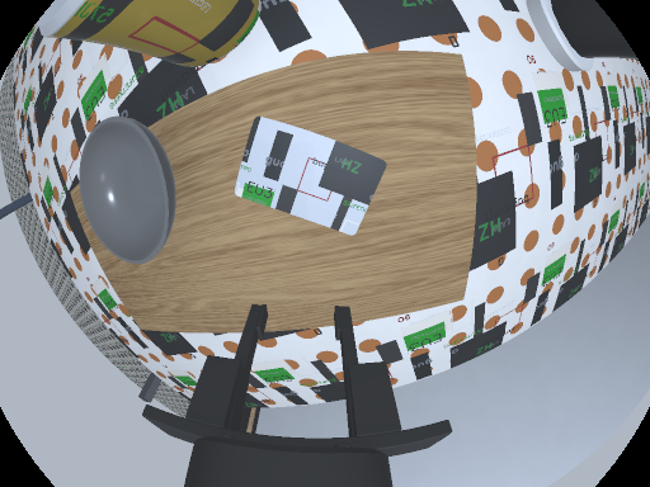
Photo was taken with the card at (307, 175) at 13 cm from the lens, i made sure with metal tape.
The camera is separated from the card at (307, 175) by 13 cm.
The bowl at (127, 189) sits 12.9 cm from the camera.
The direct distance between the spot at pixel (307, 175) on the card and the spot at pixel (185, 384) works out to 38.8 cm.
